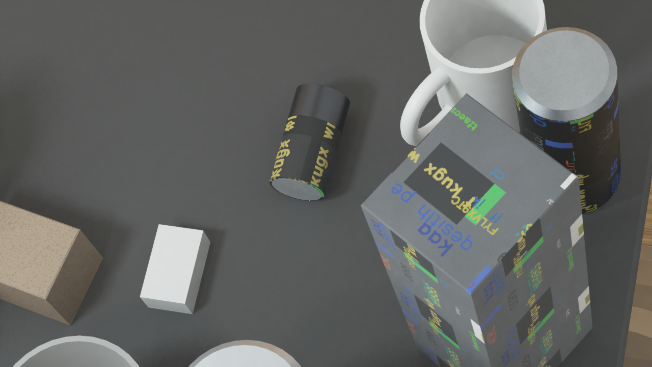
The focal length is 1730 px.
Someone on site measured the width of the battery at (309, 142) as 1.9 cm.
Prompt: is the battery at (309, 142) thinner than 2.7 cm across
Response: yes

